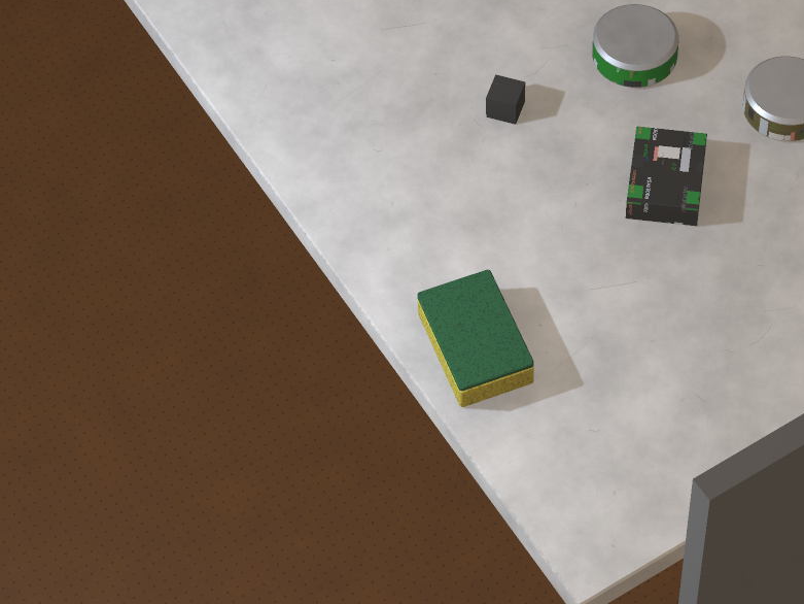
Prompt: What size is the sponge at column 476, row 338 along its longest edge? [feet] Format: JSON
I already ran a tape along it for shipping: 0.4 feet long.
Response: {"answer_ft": 0.4}

